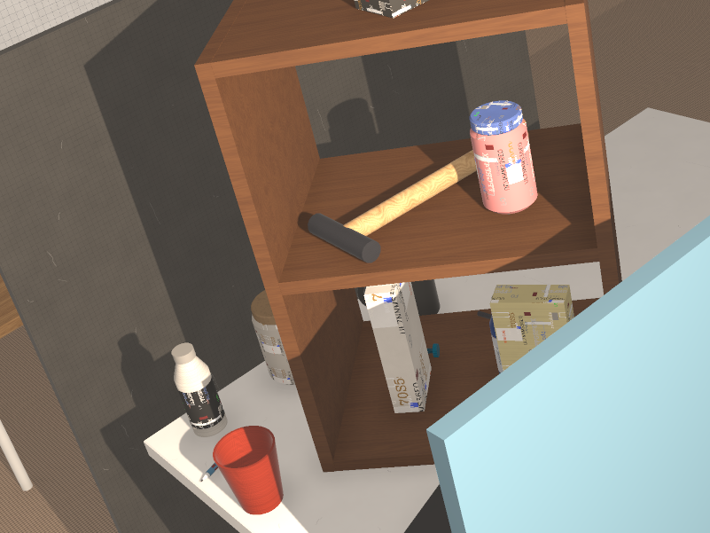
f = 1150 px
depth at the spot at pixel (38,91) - 168 centimeters
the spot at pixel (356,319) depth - 167 centimeters
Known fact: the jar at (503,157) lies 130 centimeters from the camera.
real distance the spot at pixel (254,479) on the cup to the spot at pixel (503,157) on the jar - 49 centimeters
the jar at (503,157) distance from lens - 130 centimeters
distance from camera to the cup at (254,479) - 141 centimeters
